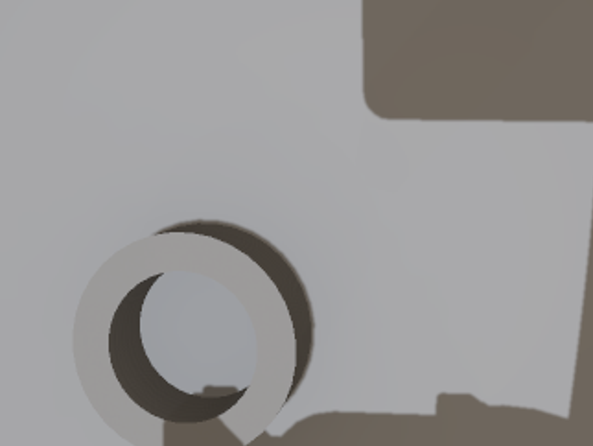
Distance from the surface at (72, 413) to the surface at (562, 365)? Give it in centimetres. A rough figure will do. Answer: 11
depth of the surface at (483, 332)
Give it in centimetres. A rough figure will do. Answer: 20
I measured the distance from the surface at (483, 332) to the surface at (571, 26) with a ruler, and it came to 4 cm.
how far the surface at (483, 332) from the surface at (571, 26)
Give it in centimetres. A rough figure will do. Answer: 4
